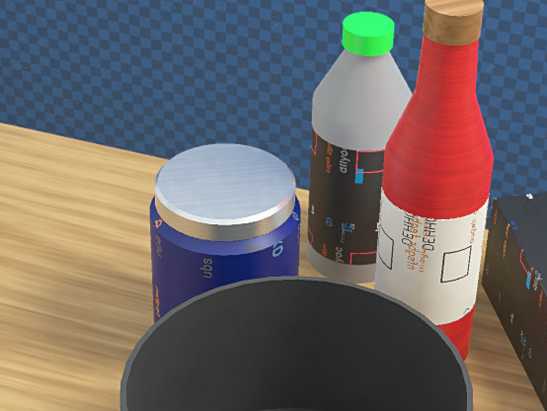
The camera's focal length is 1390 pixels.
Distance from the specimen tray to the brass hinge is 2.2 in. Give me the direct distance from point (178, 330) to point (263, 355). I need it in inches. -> Close to 2.5 in.
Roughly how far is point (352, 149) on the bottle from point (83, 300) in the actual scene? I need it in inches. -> They're about 7.6 in apart.
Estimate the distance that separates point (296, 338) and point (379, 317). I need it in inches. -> Around 2 in, point to point.
